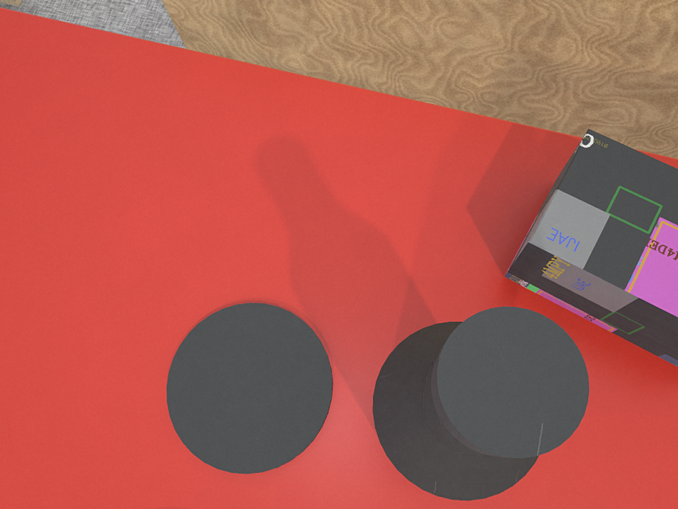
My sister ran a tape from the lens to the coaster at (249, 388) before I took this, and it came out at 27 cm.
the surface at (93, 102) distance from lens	32.3 cm
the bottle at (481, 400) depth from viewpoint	9.4 cm
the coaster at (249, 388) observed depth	27 cm
